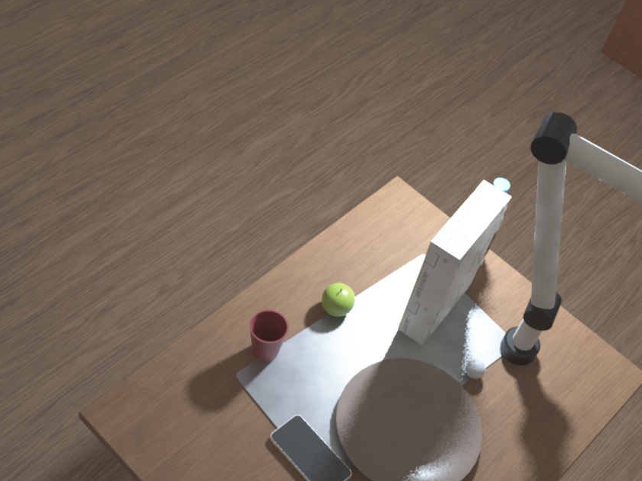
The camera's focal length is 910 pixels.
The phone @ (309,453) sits 1.56 m from the camera.
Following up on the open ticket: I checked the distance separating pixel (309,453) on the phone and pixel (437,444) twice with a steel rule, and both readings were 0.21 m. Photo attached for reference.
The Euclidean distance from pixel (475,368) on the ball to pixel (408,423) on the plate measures 0.15 m.
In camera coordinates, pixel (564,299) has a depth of 2.4 m.
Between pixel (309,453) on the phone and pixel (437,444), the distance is 0.21 m.
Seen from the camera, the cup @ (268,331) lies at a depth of 1.55 m.
